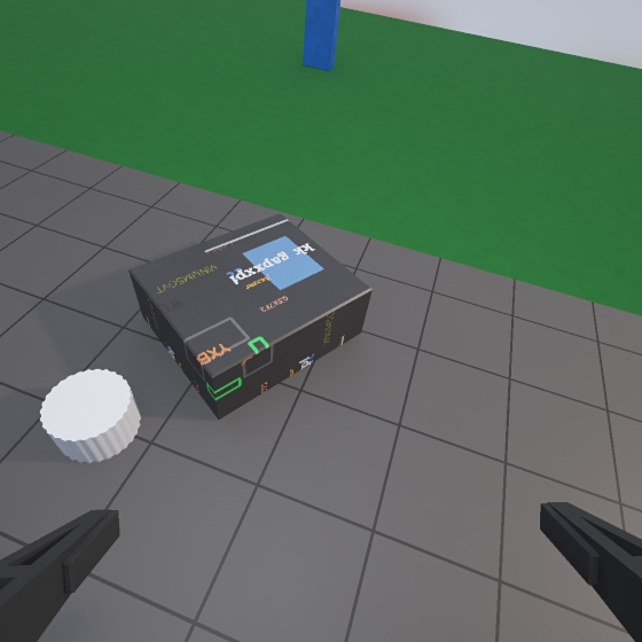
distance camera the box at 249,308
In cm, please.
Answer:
17.5 cm
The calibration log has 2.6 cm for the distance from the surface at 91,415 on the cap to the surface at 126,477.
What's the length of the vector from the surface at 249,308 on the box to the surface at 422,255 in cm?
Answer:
13.1 cm
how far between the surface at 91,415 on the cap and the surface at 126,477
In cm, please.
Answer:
2.6 cm
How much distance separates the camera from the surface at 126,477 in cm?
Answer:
15.6 cm
